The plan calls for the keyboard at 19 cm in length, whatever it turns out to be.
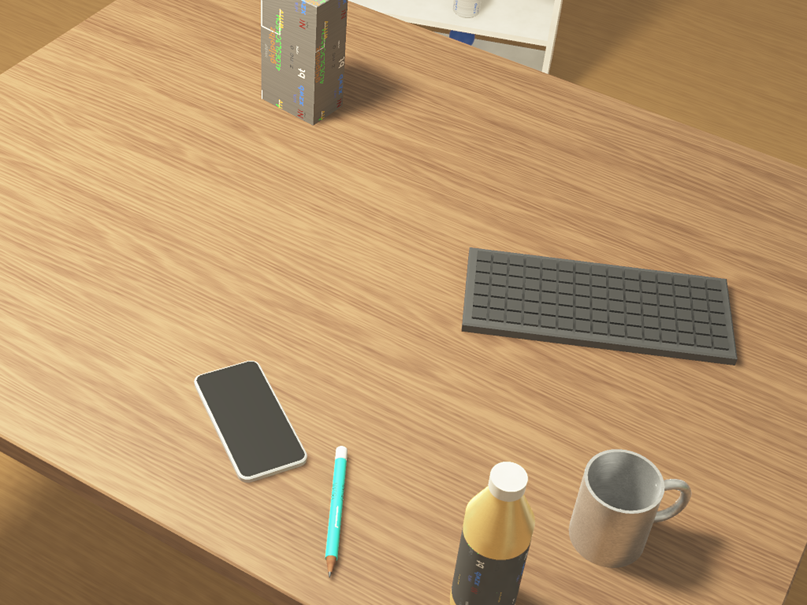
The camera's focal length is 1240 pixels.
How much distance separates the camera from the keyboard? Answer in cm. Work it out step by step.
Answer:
True span ≈ 30.1 cm
Endpoints: (465, 289), (732, 322)
Span in pixels = √((732 − 465)² + (322 − 289)²) = 269 px
Distance from the camera = focal length × true span ÷ span in pixels = 1240 × 30.1 ÷ 269 = 138.8 cm
